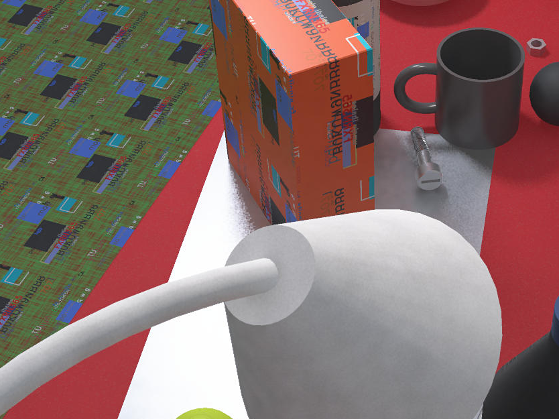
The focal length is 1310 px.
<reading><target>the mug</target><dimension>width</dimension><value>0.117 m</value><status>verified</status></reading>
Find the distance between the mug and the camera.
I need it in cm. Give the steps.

Actual size = 11.7 cm (as stated)
Edges: (395, 80), (521, 92)
Apparent size = √((521 - 395)² + (92 - 80)²) = 127 px
Depth = focal length × actual size / apparent size = 1310 × 11.7 / 127 = 120.7 cm
